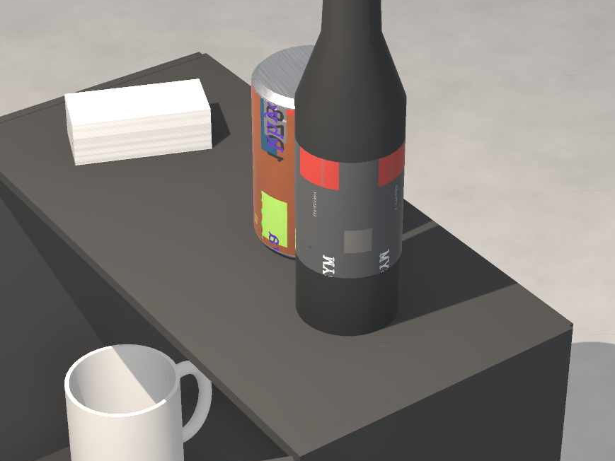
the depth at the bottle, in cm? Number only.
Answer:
97.3
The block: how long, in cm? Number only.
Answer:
9.2
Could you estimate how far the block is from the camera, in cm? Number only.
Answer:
118
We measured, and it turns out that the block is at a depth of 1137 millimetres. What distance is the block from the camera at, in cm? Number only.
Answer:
113.7
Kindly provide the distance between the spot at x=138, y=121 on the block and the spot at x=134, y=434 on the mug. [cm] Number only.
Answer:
22.9
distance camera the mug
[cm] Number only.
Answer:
123.6
